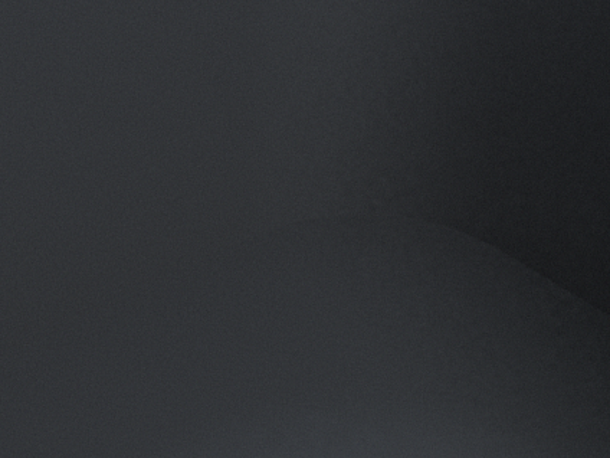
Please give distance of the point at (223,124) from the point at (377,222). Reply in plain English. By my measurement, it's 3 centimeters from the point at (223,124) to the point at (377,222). As the crow flies, the point at (223,124) to the point at (377,222) is 3 centimeters.
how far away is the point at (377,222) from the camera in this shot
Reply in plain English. The distance between the lens and the point at (377,222) is 39 centimeters.
